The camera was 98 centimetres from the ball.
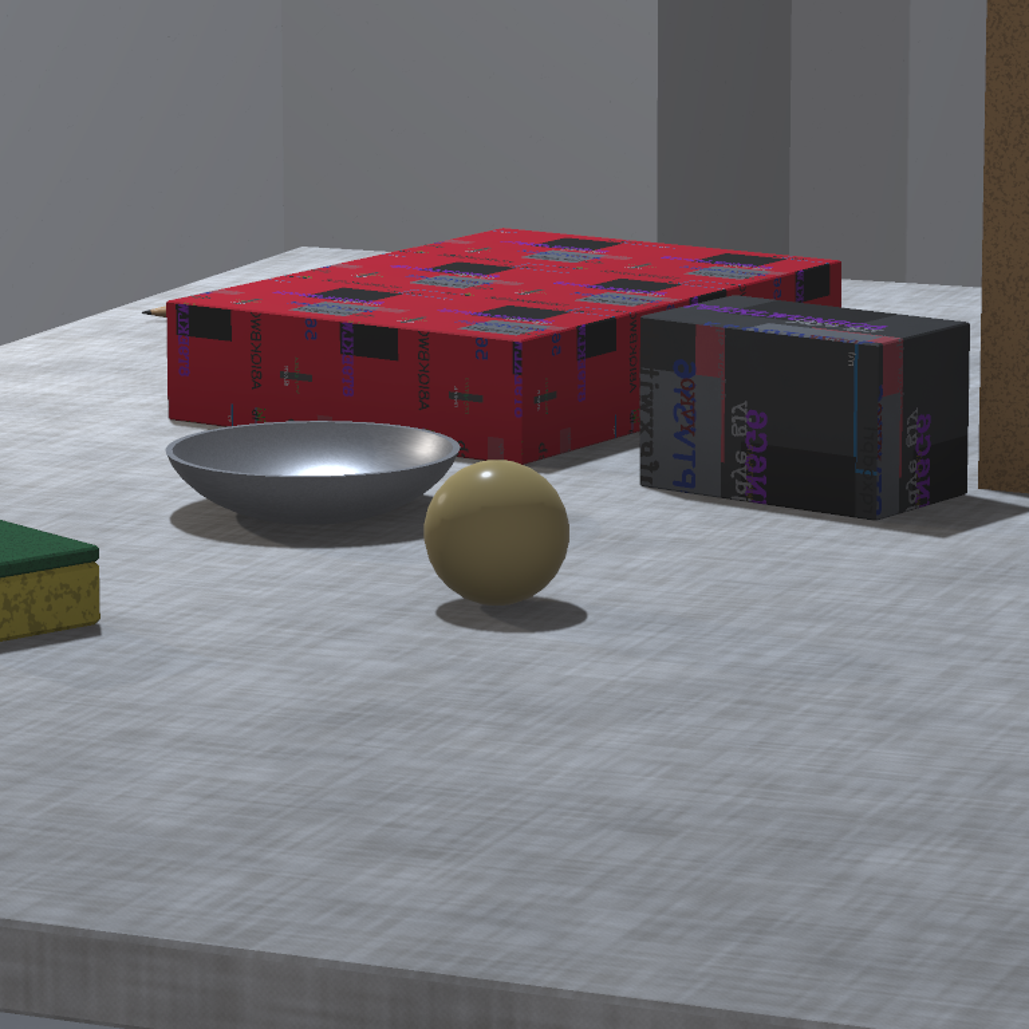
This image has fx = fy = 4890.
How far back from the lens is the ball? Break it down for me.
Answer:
Depth = 98.0 cm (given)
Answer: 98.0 cm
